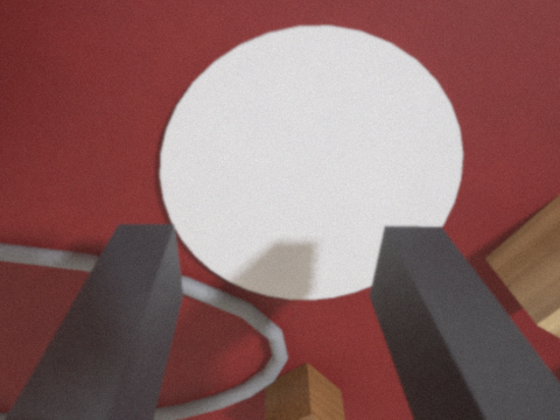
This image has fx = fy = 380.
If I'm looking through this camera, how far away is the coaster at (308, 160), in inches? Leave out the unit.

4.7

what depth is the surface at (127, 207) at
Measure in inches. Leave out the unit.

5.1

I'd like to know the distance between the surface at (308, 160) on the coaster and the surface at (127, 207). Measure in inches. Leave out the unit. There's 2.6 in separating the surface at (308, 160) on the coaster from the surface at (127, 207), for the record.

2.6

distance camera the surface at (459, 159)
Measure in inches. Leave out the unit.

4.7

